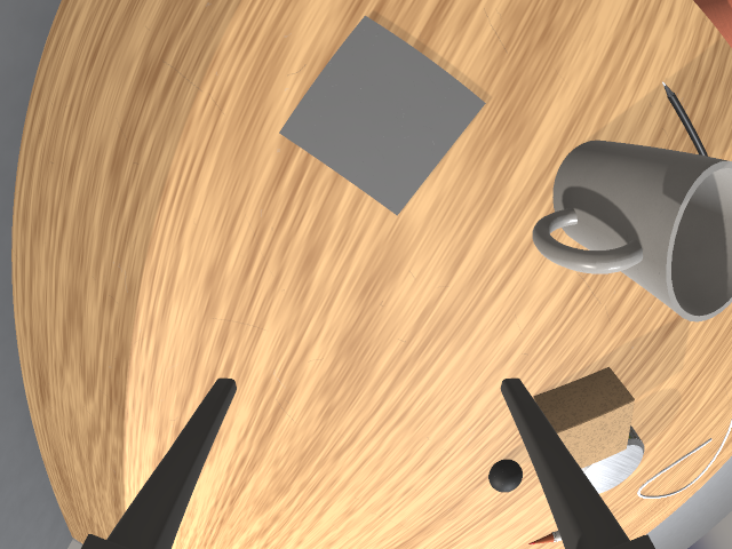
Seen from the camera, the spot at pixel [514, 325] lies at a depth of 9.8 inches.
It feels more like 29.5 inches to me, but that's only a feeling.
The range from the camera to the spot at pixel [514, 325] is 9.8 inches.
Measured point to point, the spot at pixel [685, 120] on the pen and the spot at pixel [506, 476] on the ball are 12.8 inches apart.
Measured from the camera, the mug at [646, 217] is 4.8 inches away.
